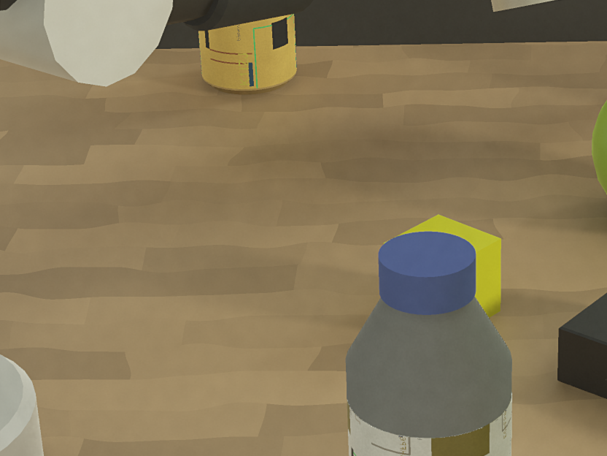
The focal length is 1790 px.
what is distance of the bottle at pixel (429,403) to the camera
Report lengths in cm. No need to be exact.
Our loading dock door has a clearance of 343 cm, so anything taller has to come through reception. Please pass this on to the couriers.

54

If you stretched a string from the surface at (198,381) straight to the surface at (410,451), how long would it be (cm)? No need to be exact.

19

